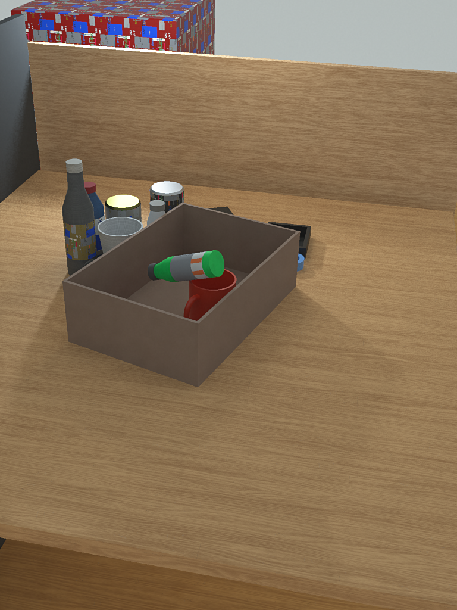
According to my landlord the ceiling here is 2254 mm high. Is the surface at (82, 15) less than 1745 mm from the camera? No.
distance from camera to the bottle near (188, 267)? 1303 mm.
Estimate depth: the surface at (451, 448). 1129 mm.
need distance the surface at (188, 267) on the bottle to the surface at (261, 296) 156 mm.
